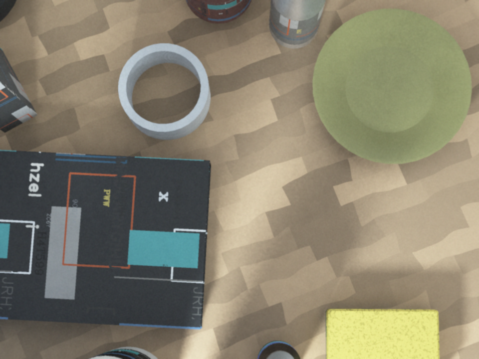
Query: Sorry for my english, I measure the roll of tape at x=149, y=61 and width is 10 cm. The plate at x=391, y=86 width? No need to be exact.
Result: About 18 cm.
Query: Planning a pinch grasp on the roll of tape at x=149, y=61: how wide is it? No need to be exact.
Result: 10 cm.
